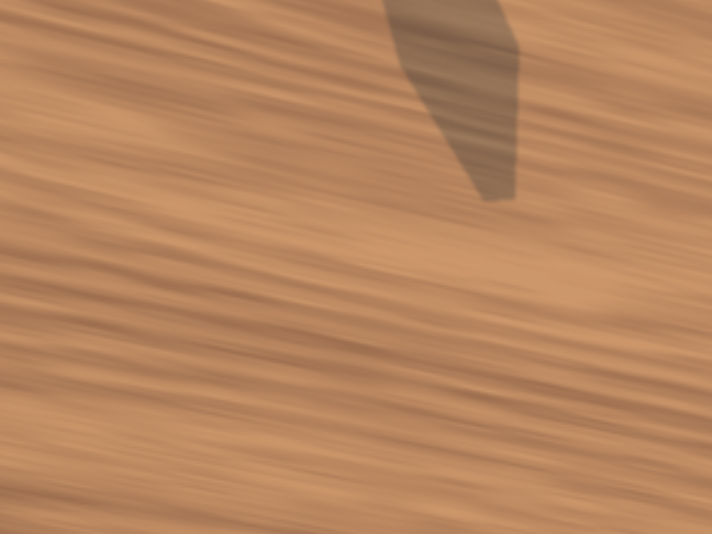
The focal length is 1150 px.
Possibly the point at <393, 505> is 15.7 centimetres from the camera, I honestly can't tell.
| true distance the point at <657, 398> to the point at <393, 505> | 4.6 centimetres |
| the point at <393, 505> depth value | 18.6 centimetres |
